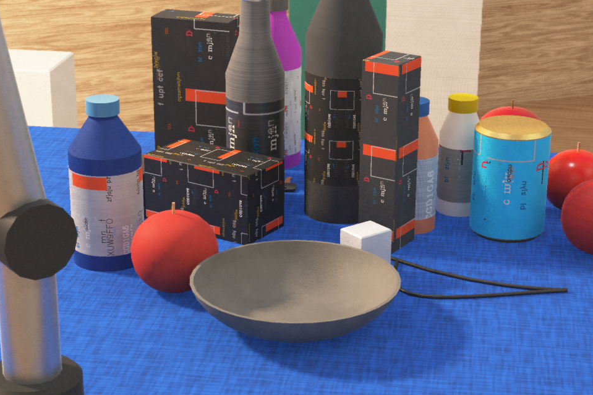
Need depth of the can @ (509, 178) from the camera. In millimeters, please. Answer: 1280 mm
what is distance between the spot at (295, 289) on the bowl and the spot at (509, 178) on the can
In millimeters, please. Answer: 248 mm
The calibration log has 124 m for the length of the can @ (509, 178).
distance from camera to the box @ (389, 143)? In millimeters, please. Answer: 1239 mm
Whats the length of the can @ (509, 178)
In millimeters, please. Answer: Roughly 124 mm. The 124 m figure must have the wrong number or unit.
